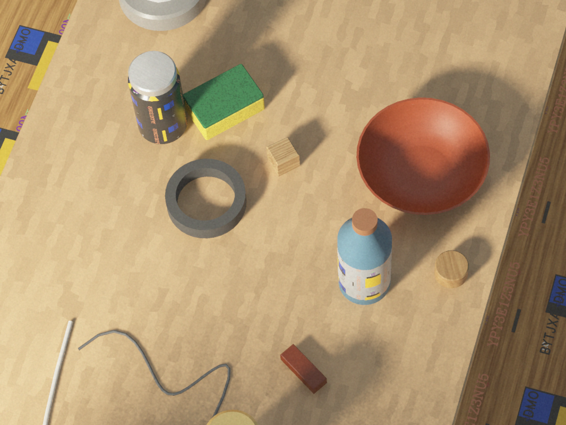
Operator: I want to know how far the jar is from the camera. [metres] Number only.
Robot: 2.2
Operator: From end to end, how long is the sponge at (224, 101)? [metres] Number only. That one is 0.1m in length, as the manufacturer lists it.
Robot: 0.1
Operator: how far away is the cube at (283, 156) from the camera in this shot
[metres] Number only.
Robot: 2.3
